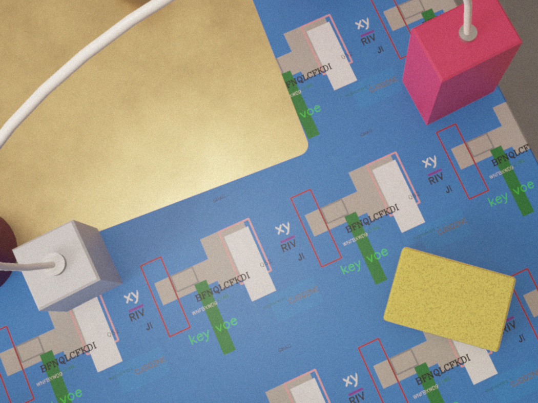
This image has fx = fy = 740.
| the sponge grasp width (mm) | 72 |
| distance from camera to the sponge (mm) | 696 |
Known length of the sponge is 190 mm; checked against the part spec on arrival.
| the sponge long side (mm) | 190 |
